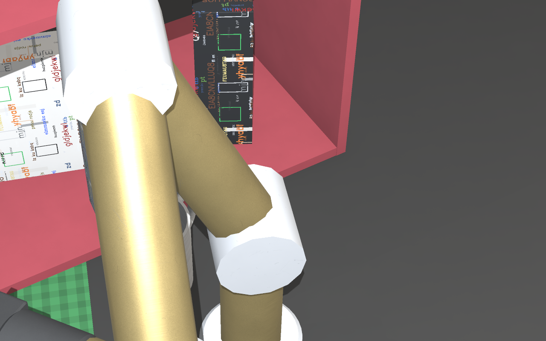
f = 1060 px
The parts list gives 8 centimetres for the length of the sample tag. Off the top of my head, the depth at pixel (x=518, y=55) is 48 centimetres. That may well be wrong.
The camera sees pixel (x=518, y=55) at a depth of 136 centimetres.
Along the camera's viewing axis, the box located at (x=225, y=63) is 113 centimetres out.
